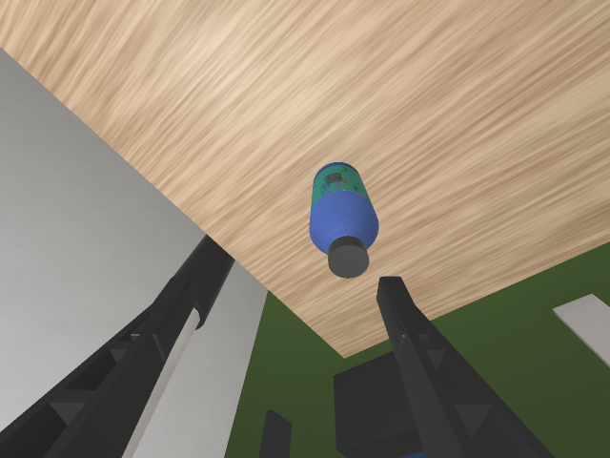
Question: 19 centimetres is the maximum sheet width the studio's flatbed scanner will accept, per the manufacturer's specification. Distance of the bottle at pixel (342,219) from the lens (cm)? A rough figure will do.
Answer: Around 21 centimetres.

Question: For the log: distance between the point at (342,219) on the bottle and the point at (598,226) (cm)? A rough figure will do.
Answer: Around 38 centimetres.

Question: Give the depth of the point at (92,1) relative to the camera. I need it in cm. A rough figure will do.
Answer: Around 26 centimetres.

